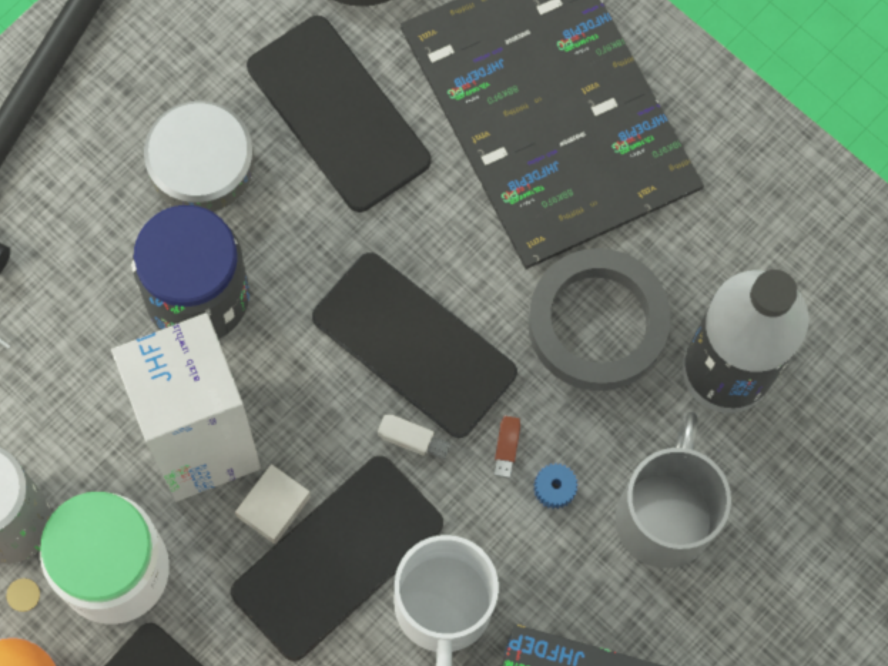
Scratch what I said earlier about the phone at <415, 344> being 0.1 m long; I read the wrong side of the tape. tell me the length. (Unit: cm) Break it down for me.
Depth ≈ 153.0 cm
Endpoints: (338, 282), (490, 405)
Size in pixels = √((490 - 338)² + (405 - 282)²) = 196 px
Focal length ≈ 1980 px
Actual size = depth × size in pixels / focal length = 153.0 × 196 / 1980 = 15.1 cm
